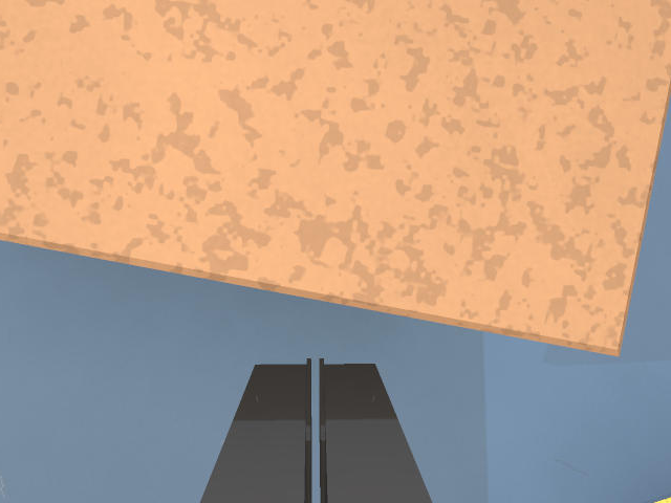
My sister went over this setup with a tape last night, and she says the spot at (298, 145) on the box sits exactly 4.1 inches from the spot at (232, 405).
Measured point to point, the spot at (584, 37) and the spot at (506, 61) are 0.4 inches apart.
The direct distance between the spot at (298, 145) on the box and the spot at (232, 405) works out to 4.1 inches.
